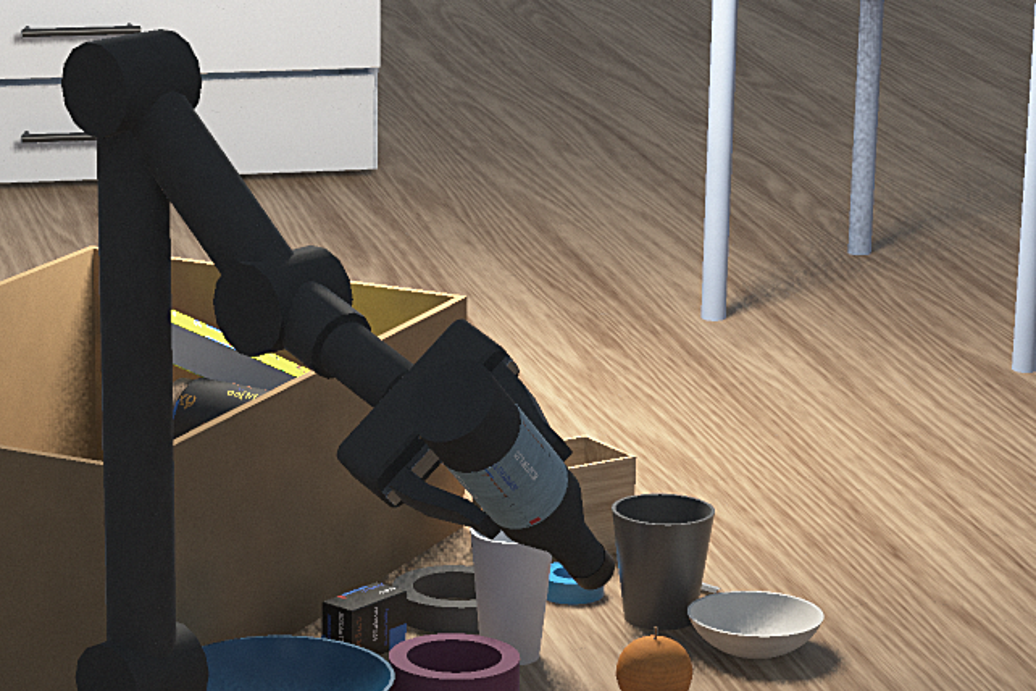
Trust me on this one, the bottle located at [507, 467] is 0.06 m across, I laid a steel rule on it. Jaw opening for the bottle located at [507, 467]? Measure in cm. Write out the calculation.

Actual size = 6.0 cm (given)
No estimate is needed, so the answer is 6.0 cm.
